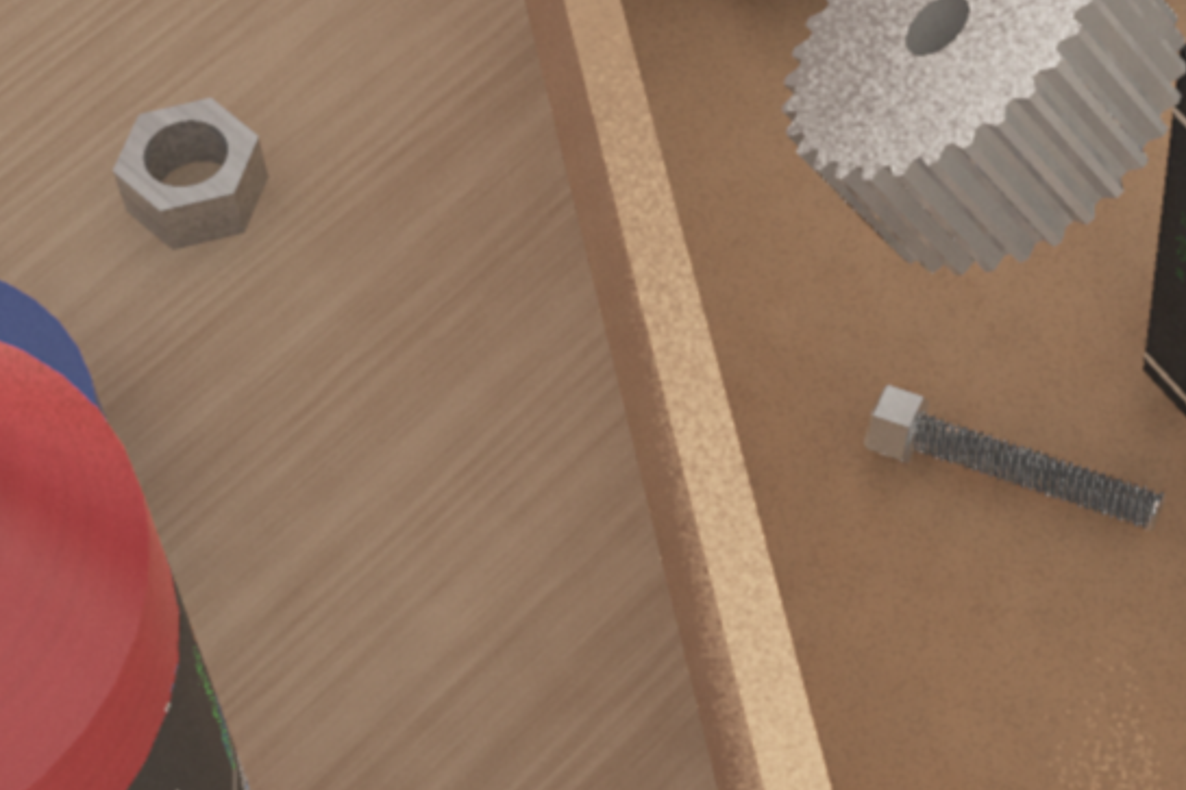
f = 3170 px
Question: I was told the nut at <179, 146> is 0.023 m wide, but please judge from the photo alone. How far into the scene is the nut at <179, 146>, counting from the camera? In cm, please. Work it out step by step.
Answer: Physical size ≈ 2.2 cm
Edge pixels: (120, 190), (262, 157)
Size in pixels = √((262 - 120)² + (190 - 157)²) = 146 px
Distance = focal length · physical size / size in pixels = 3170 · 2.2 / 146 = 47.8 cm
